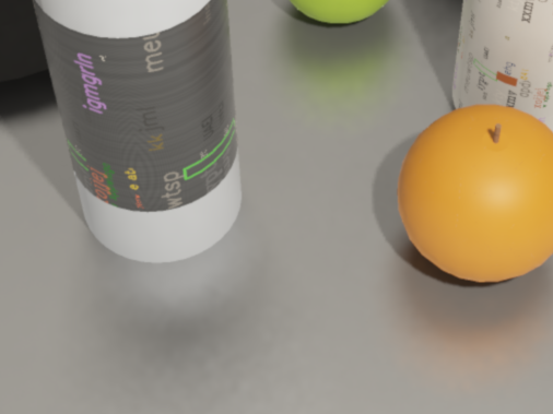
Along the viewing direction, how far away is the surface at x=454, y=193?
around 560 mm
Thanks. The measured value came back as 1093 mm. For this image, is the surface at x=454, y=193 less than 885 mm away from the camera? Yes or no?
no
